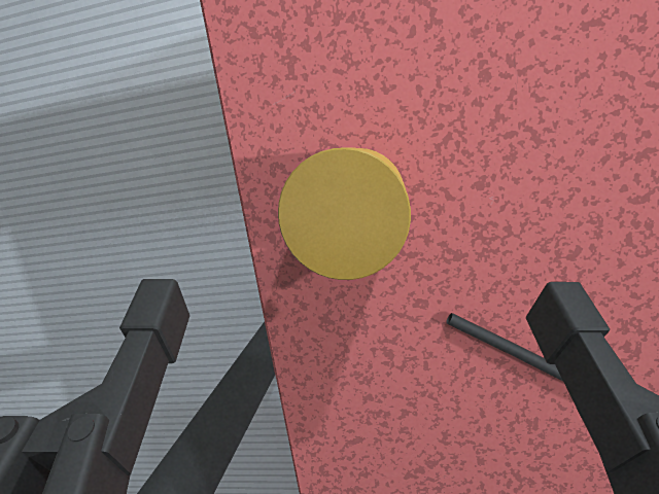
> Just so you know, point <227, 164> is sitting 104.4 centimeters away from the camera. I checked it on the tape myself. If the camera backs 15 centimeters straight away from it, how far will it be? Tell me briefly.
That comes to 119.4 centimeters.
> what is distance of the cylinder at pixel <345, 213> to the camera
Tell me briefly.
The depth is 13 centimeters.
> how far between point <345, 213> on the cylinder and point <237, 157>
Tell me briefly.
8.8 centimeters
